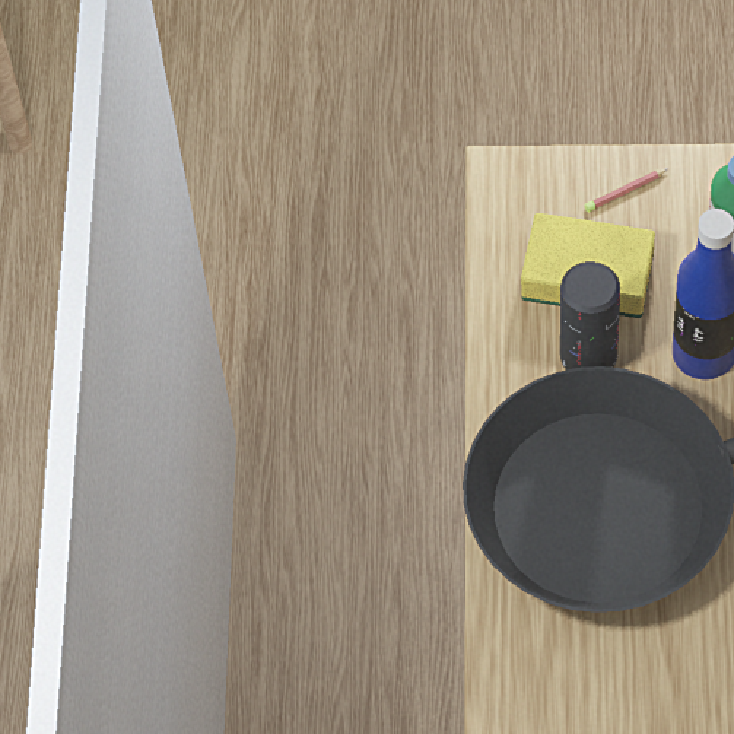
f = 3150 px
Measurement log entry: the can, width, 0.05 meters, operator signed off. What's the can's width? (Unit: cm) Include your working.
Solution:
Real size = 5.0 cm (as stated)
There's nothing to calculate: the width is 5.0 cm.
